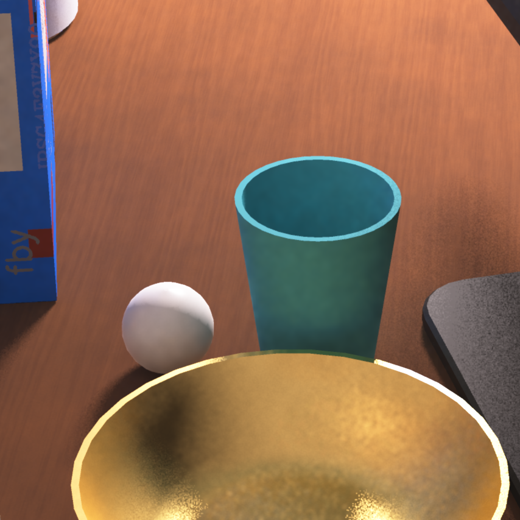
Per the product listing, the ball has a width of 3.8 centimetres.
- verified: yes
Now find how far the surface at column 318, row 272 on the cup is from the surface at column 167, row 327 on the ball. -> ~7.3 centimetres
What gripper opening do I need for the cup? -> ~6.1 centimetres
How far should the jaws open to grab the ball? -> 3.8 centimetres
